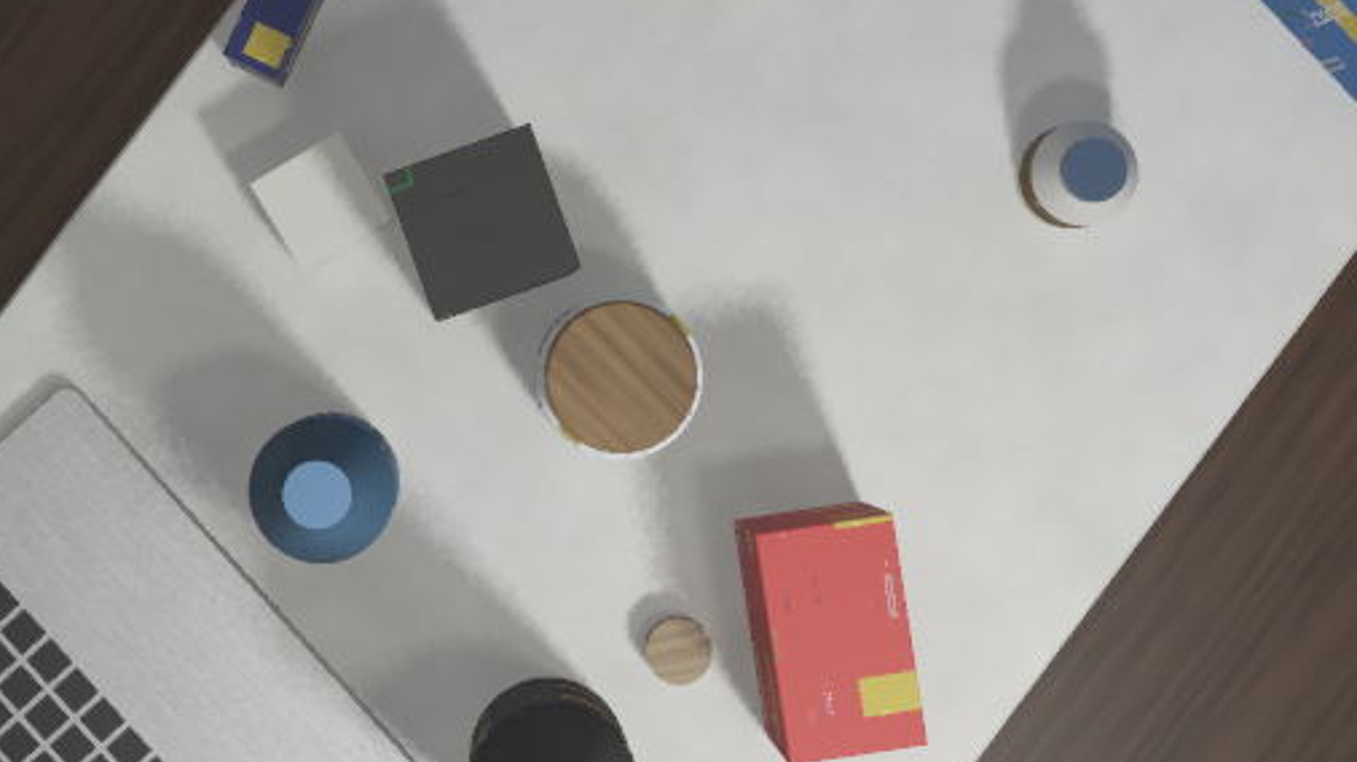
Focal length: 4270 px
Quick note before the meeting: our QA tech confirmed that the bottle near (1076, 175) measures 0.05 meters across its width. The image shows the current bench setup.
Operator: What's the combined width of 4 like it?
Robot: 0.2 meters.
